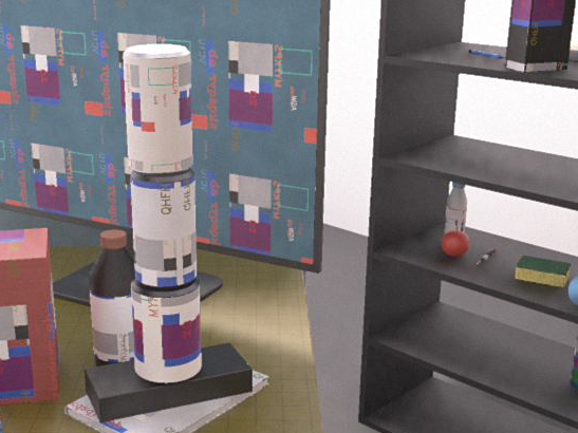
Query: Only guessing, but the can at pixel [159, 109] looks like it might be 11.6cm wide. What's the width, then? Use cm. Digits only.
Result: 6.4
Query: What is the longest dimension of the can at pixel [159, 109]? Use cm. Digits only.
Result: 12.8
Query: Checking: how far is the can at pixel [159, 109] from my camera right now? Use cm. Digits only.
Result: 85.6
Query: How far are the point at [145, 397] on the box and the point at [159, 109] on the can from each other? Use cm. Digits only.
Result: 31.2
